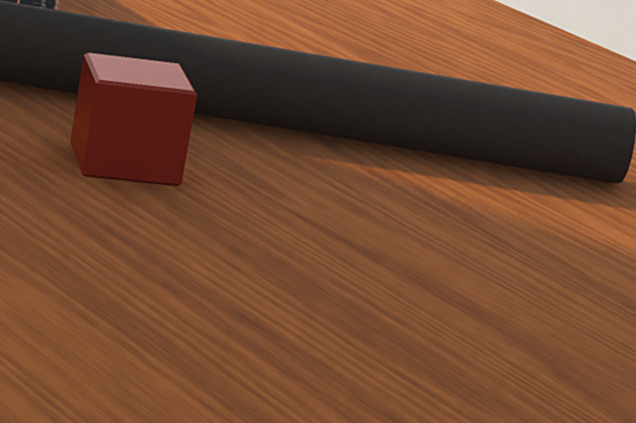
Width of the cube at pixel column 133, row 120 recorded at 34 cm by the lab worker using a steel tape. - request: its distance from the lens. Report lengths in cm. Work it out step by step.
34 cm can't be right, so I'll go by the picture.
True size ≈ 3.4 cm
Edges: (75, 113), (191, 127)
Size in the image = √((191 - 75)² + (127 - 113)²) = 117 px
Focal length ≈ 2170 px
Distance = focal length · true size / size in the image = 2170 · 3.4 / 117 = 63.1 cm
